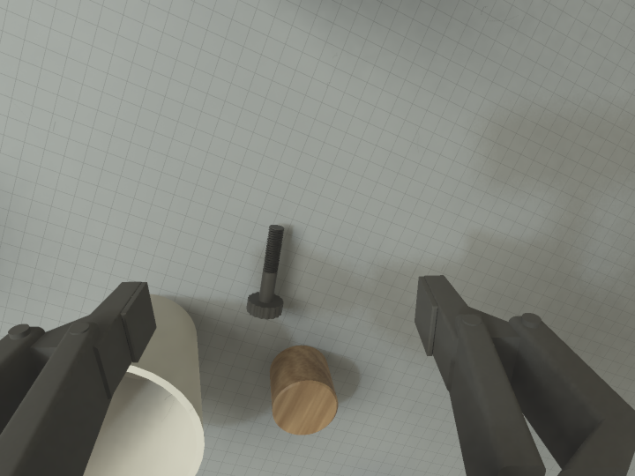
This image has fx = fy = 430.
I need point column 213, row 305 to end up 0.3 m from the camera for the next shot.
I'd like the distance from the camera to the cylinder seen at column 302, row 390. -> 0.223 m
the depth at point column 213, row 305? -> 0.238 m
